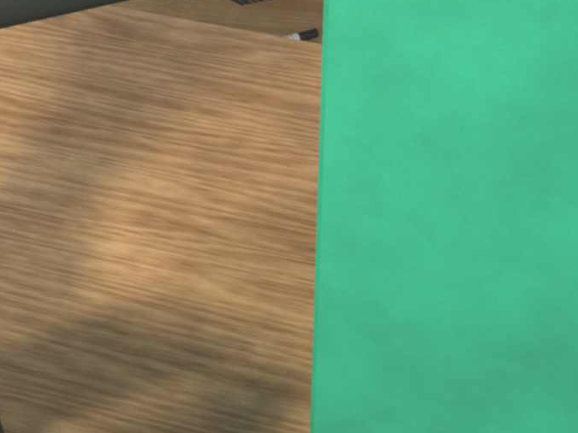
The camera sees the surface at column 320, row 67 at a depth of 118.1cm.
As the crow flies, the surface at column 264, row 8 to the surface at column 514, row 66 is 193.8cm.
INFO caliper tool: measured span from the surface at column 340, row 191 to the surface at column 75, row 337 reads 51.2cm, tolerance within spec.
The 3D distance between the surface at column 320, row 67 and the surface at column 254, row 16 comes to 103cm.
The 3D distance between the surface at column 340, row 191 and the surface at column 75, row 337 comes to 51.2cm.
